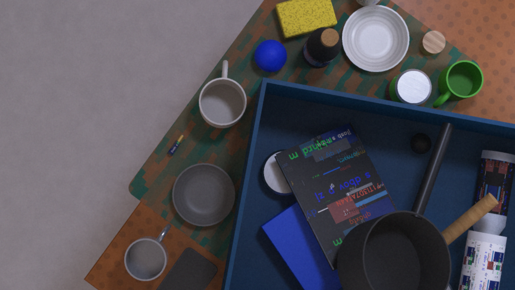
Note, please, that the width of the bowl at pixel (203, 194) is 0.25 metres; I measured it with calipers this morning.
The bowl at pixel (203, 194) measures 0.25 metres across.
